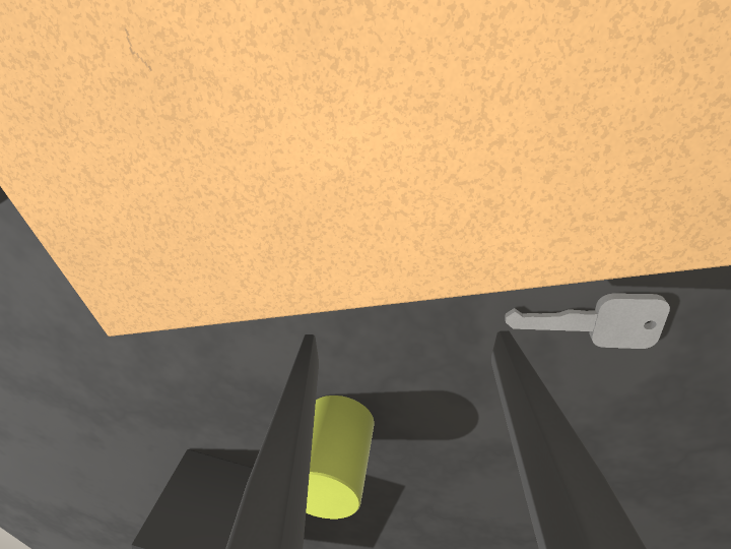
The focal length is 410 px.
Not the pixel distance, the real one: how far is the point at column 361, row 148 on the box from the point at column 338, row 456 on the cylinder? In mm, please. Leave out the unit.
142
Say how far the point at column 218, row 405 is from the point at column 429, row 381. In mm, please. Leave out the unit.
114
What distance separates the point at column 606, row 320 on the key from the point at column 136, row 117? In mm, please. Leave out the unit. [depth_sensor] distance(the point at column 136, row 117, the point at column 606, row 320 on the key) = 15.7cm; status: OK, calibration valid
157
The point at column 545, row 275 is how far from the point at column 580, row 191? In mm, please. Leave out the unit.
17
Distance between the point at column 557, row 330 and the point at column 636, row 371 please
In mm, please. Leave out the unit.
38
